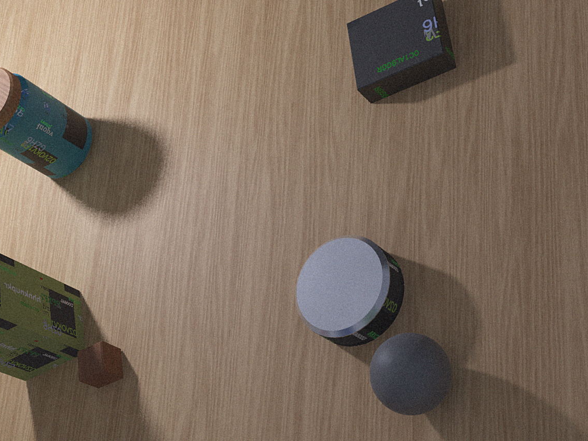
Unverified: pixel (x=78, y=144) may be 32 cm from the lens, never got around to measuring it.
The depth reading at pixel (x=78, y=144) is 110.8 cm.
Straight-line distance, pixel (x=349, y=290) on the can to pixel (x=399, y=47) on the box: 21.9 cm.
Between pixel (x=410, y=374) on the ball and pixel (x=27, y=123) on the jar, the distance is 48.1 cm.
